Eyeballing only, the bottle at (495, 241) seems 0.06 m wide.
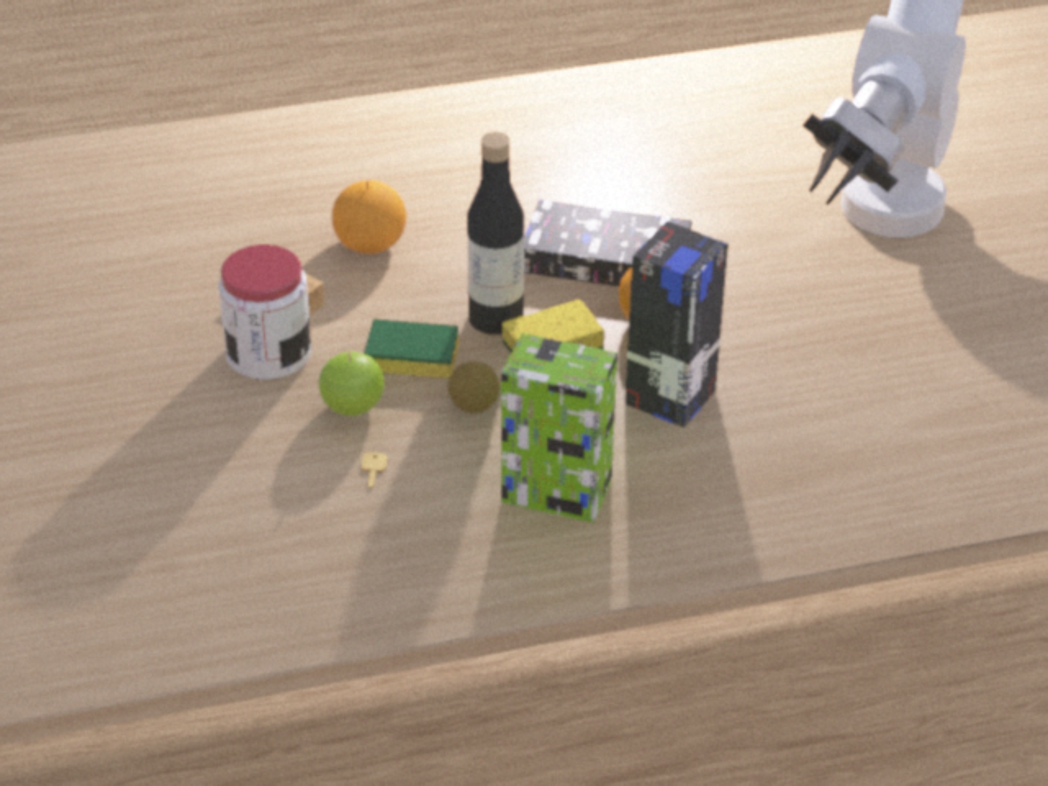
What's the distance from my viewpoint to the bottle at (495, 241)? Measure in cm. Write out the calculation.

Physical span ≈ 5.8 cm
Edges: (467, 233), (523, 233)
Apparent span = 523 − 467 = 56 px
Focal length ≈ 2160 px
Distance = focal length × physical span ÷ apparent span = 2160 × 5.8 ÷ 56 = 223.7 cm
